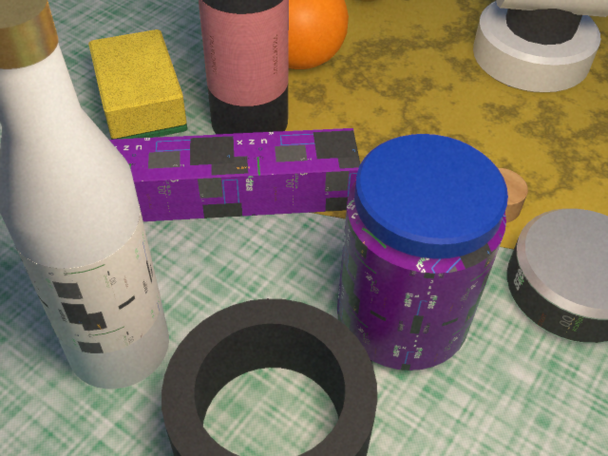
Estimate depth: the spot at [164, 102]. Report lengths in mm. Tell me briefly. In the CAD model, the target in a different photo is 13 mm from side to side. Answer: Roughly 525 mm from the viewpoint.
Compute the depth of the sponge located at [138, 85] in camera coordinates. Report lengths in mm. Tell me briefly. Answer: Roughly 532 mm from the viewpoint.
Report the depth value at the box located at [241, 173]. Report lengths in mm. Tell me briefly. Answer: Close to 468 mm.
